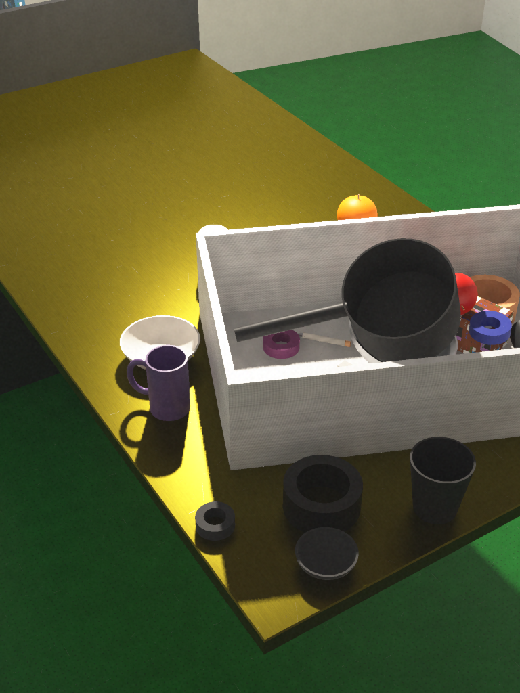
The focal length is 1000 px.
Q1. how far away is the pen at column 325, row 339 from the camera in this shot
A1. Roughly 1.72 meters.

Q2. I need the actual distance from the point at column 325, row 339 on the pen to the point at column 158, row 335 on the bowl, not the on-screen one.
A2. About 0.29 meters, straight-line.

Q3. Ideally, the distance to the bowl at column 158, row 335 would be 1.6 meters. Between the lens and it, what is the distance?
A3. 1.73 meters.

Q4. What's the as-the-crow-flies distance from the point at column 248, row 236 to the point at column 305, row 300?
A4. 0.18 meters or so.

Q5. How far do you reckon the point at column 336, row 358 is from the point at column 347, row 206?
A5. They're about 0.4 meters apart.

